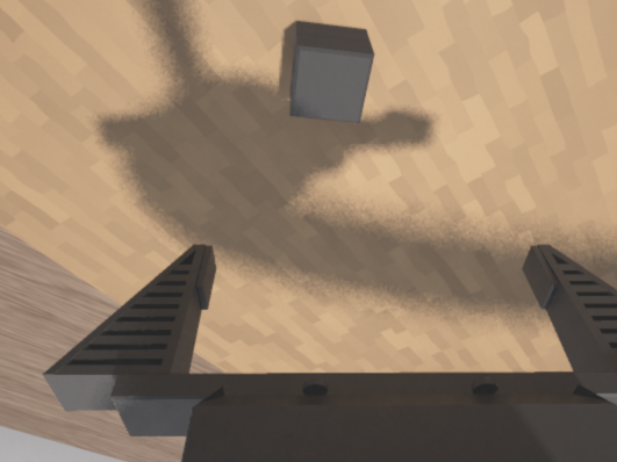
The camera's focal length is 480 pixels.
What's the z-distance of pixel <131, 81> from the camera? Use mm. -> I'd estimate 235 millimetres.
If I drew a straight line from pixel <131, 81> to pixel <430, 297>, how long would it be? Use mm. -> About 244 millimetres, straight-line.
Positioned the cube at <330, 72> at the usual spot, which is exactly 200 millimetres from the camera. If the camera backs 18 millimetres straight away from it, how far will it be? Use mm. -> That would be 218 millimetres.
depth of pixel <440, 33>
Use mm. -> That's 222 millimetres.
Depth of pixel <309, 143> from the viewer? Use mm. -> 260 millimetres.
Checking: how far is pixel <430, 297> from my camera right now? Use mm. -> 351 millimetres.
